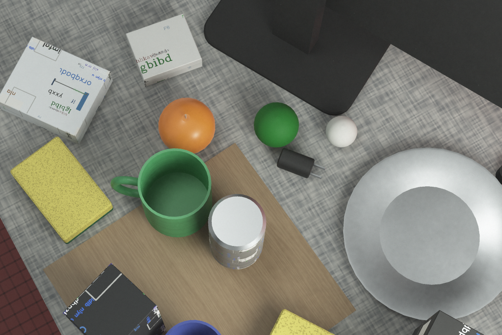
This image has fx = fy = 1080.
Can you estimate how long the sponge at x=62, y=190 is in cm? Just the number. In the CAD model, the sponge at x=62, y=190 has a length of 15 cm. 15
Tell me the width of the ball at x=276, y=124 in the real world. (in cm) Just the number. 7
